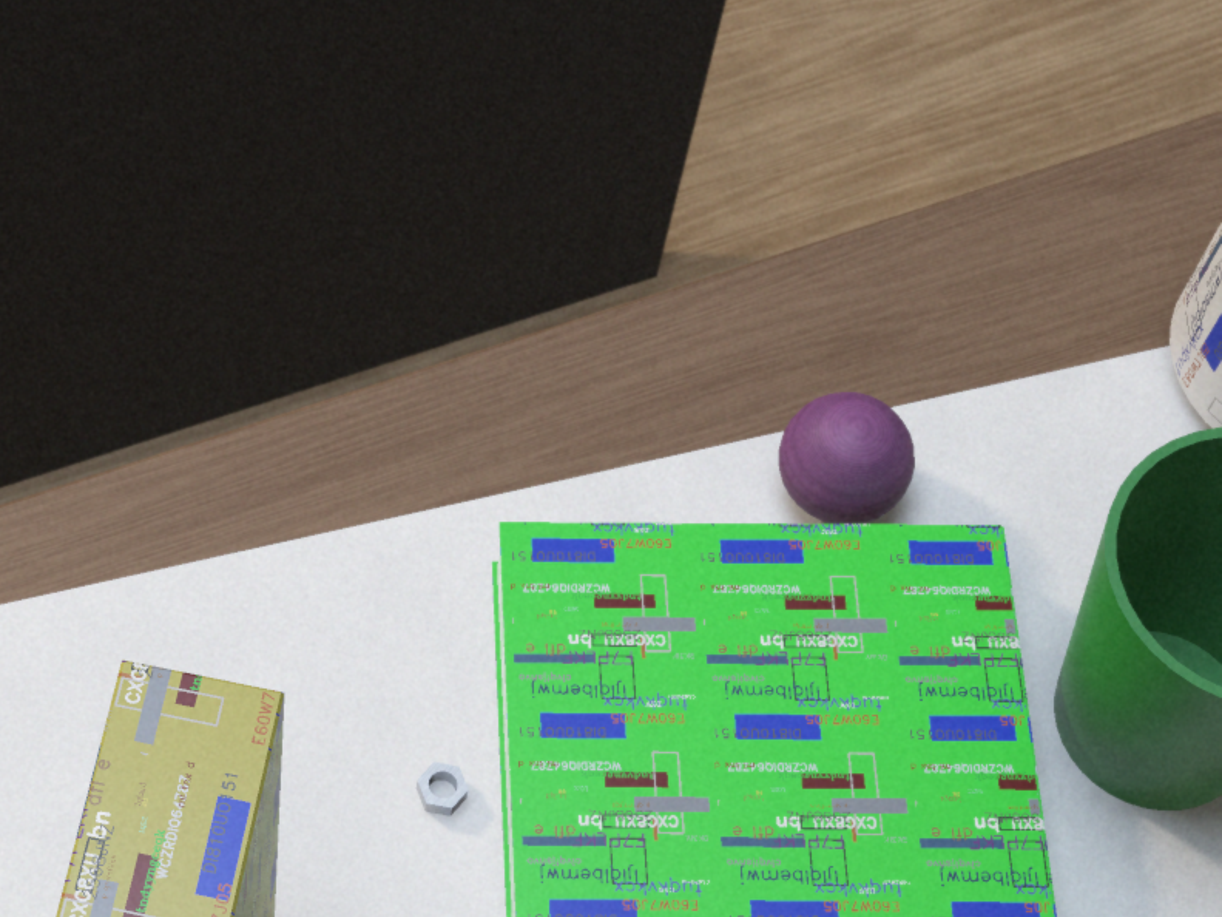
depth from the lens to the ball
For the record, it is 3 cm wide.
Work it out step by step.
Real size = 3.0 cm, as given
Opposite edges: (779, 458), (914, 458)
Size in the image = 914 − 779 = 135 px
Focal length ≈ 2880 px
Depth = focal length × real size ÷ size in the image = 2880 × 3.0 ÷ 135 = 64.0 cm
